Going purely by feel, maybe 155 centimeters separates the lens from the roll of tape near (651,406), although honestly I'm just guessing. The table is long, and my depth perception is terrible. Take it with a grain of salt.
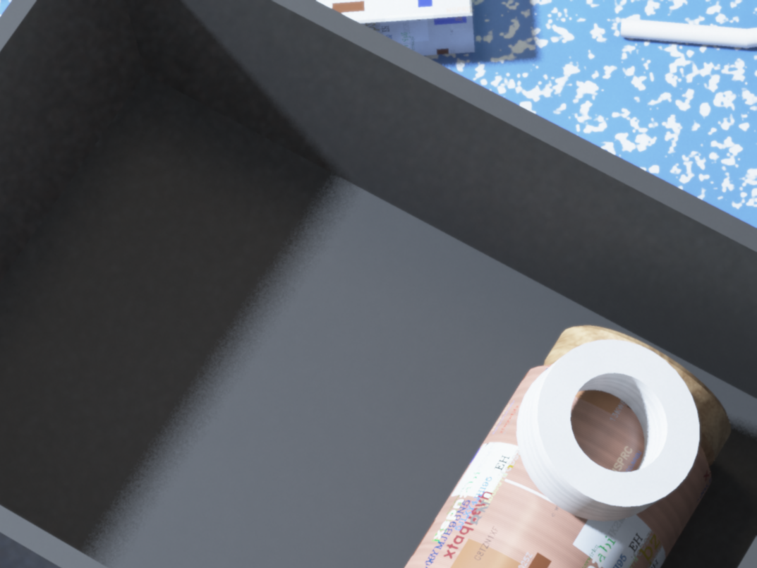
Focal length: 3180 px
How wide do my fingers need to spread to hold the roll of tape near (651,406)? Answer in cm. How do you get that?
Distance ≈ 98.9 cm
Endpoints: (535, 484), (679, 376)
Apparent span = √((679 − 535)² + (484 − 376)²) = 180 px
Actual span = distance × apparent span / focal length = 98.9 × 180 / 3180 = 5.6 cm
